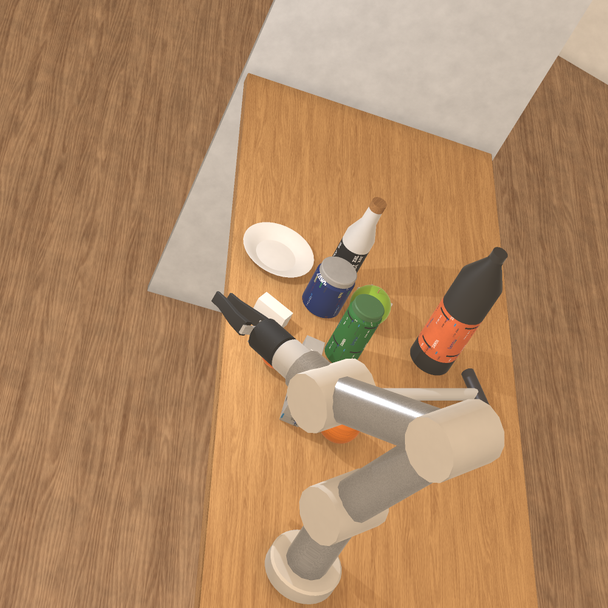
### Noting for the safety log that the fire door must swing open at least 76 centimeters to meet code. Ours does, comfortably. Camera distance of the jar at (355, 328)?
~270 centimeters

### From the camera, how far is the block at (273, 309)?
~276 centimeters

